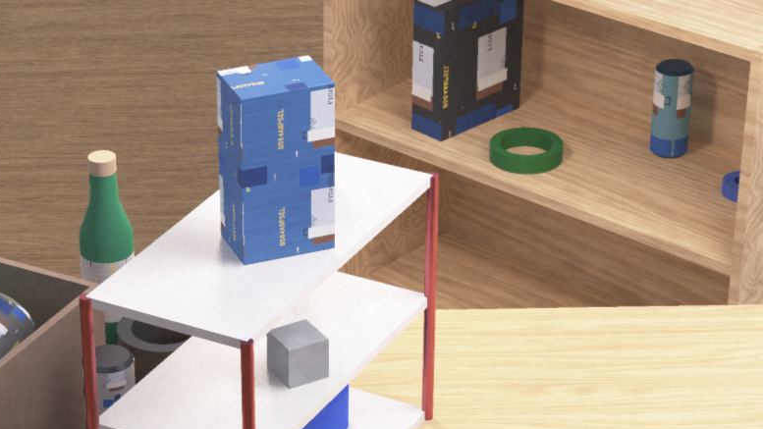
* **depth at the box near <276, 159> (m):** 2.3
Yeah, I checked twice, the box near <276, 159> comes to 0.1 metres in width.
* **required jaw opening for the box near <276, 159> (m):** 0.1
